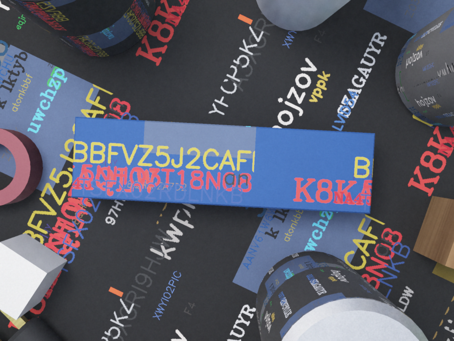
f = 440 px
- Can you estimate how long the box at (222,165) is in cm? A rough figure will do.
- 18 cm
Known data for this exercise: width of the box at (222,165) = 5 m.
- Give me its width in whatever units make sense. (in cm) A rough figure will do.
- Roughly 5 cm. The 5 m figure must have the wrong number or unit.
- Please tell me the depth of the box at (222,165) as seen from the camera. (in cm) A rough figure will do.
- 26 cm
